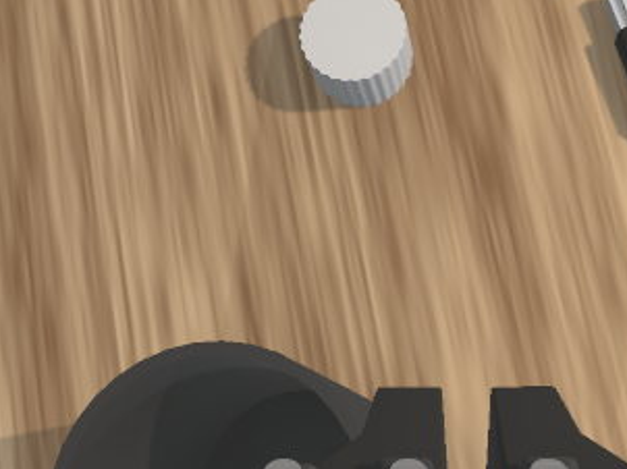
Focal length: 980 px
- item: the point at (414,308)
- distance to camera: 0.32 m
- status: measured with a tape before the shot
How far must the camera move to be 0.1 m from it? 0.22 m
